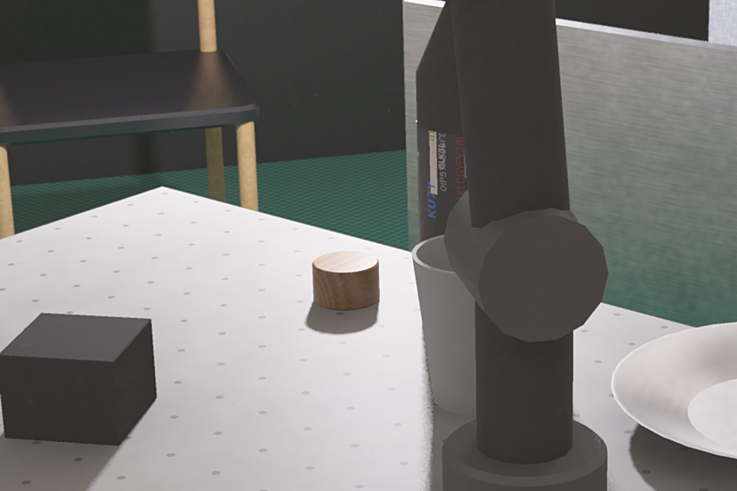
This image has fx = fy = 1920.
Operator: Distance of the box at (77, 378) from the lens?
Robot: 47.9 inches
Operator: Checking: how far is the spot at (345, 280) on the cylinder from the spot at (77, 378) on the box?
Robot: 11 inches
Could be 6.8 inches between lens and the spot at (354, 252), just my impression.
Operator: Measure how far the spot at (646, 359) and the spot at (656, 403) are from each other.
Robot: 2.1 inches
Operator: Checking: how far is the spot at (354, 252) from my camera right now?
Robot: 58.1 inches
